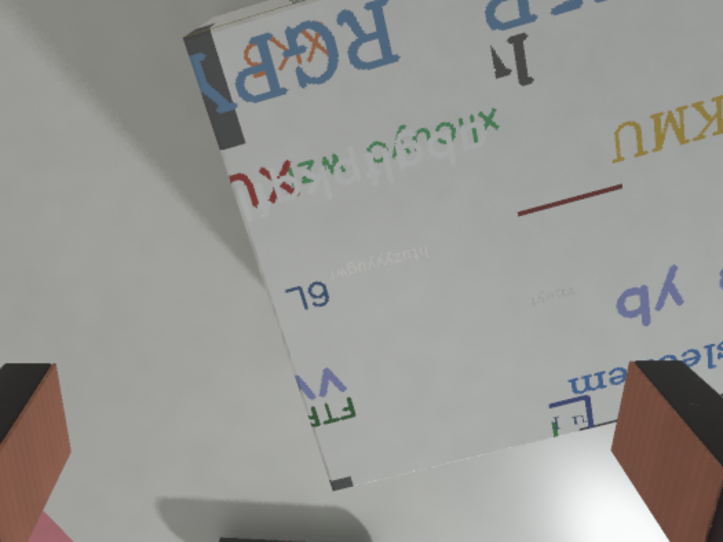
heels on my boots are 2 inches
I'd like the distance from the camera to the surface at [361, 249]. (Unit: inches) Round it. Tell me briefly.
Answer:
Approximately 6 inches.
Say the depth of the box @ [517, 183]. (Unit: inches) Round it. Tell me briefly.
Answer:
Somewhere near 6 inches.
